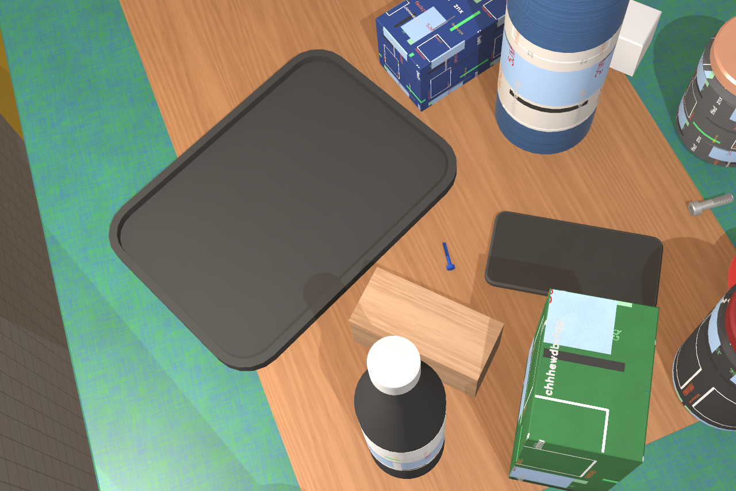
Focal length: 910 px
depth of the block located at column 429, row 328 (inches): 27.4
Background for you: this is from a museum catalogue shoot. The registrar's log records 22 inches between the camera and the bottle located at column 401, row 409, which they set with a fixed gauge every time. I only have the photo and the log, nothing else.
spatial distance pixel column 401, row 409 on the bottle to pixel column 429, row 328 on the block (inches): 6.3
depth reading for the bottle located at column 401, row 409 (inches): 22
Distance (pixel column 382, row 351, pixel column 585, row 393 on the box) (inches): 5.6
